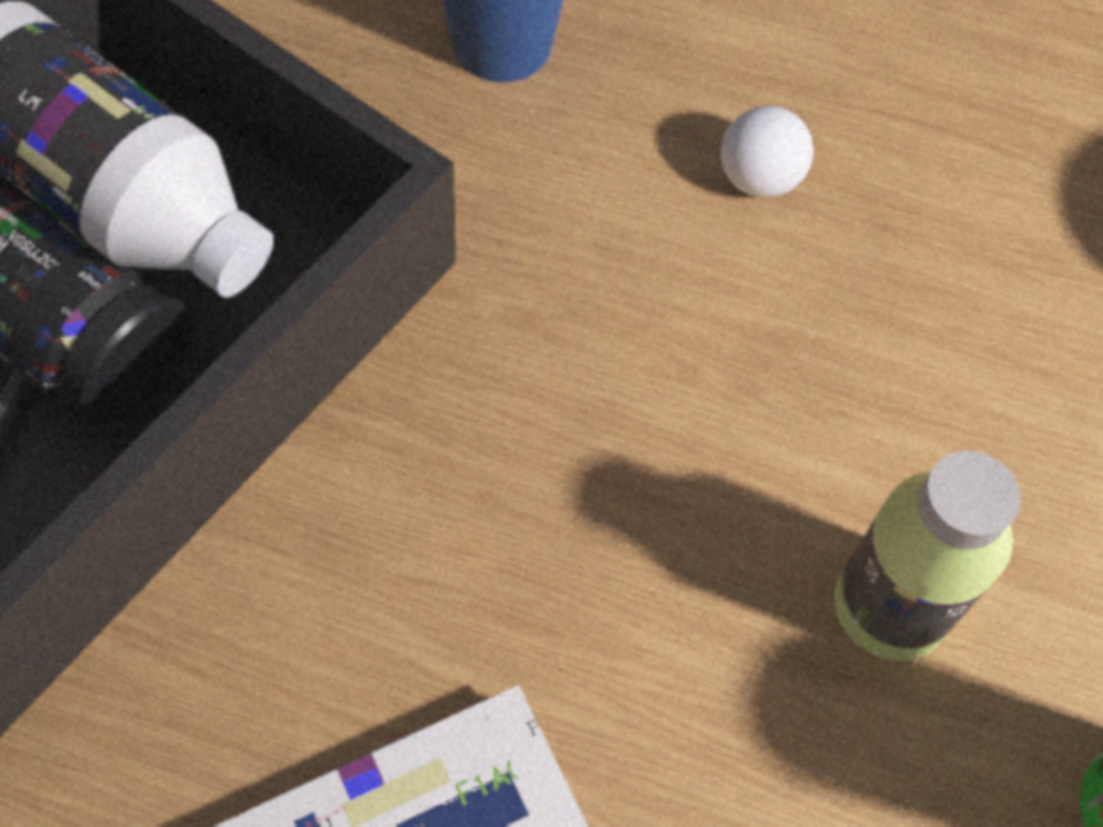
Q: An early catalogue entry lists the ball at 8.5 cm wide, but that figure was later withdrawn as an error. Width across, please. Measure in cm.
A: I'd put it at 3.9 cm.
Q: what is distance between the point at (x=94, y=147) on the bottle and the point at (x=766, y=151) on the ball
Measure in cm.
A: Somewhere around 28 cm.
